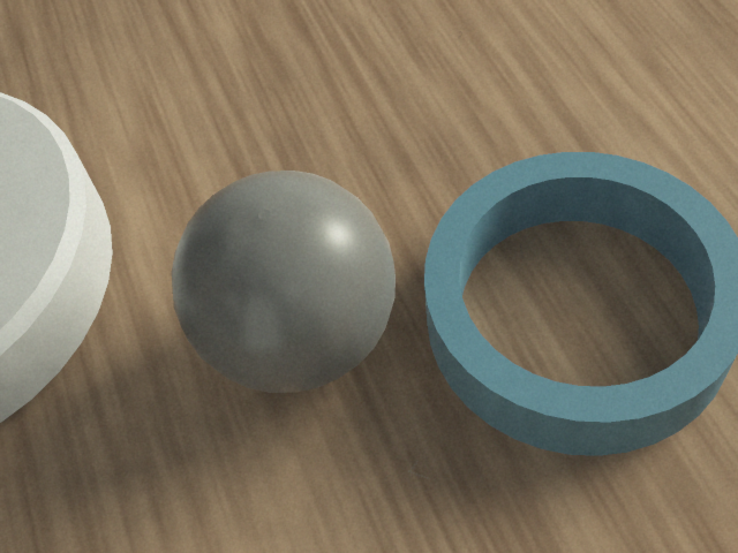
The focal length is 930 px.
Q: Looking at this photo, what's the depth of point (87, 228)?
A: It's roughly 30.5cm from the lens.
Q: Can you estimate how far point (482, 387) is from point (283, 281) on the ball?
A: Just about 6.7cm.
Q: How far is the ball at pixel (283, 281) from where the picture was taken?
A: The camera is 24.7cm from the ball at pixel (283, 281).
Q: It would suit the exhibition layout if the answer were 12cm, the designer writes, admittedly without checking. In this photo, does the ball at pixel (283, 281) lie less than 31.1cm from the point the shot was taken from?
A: Yes.
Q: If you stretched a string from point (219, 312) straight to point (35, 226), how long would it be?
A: I'd say 8.6cm.
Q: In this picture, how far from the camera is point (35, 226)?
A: Estimated at 29.8cm.
